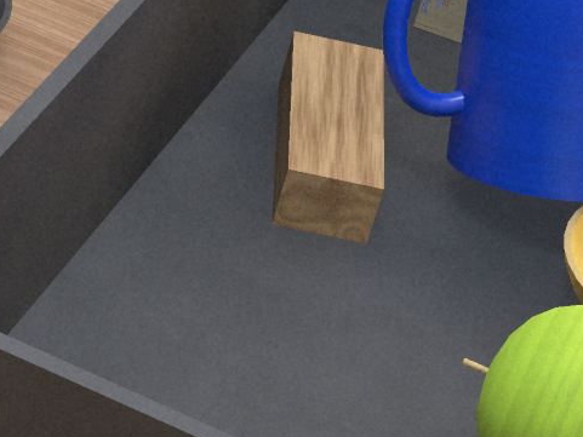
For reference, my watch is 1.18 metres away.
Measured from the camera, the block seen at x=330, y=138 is 1.305 metres away.
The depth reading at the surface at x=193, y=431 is 0.994 metres.
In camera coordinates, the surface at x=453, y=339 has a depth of 1.263 metres.
